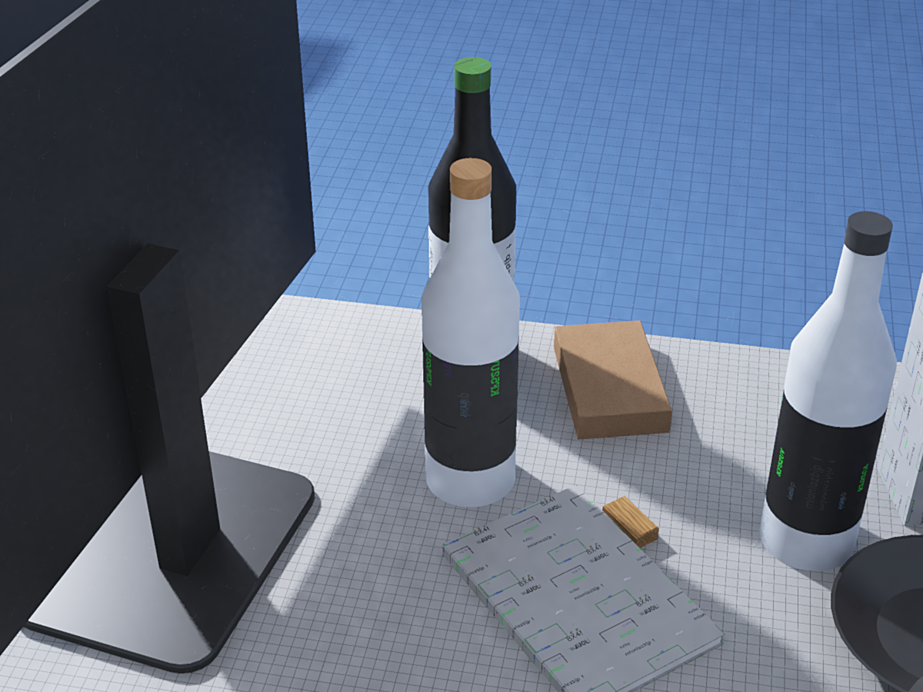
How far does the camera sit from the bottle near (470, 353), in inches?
It's roughly 43.4 in from the lens.
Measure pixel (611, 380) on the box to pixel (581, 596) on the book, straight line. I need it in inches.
Close to 9.7 in.
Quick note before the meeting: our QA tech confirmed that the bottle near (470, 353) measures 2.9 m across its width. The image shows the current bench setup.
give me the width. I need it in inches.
Roughly 2.9 in. The 2.9 m figure must have the wrong number or unit.
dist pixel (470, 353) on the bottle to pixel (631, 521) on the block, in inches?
7.8 in
